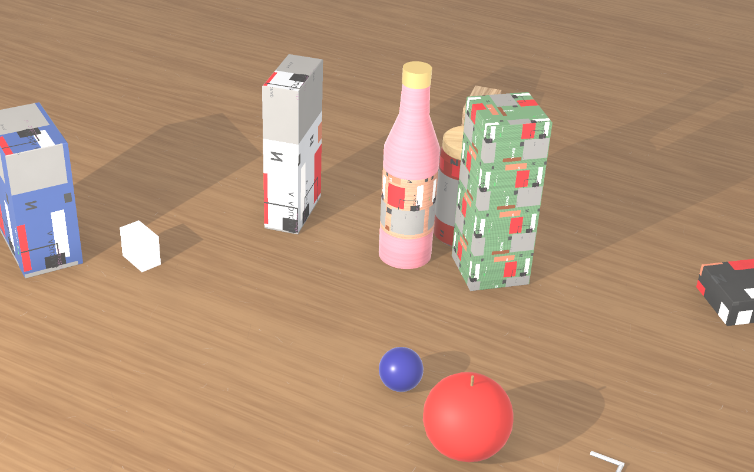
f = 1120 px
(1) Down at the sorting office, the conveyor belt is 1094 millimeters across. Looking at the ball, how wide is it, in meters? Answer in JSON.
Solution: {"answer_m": 0.042}
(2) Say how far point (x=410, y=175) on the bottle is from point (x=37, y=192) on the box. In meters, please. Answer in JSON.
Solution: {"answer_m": 0.387}
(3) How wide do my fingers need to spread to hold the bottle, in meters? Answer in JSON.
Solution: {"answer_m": 0.059}
